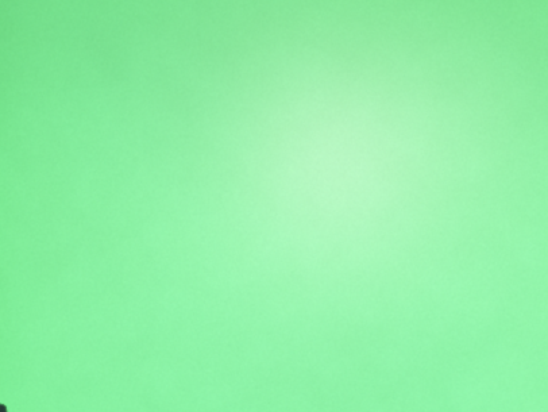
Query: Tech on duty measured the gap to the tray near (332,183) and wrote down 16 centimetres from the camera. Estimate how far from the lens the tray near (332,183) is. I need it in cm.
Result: 16
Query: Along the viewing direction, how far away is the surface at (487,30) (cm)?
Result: 15.3
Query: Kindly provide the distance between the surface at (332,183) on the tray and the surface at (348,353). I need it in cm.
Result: 4.2
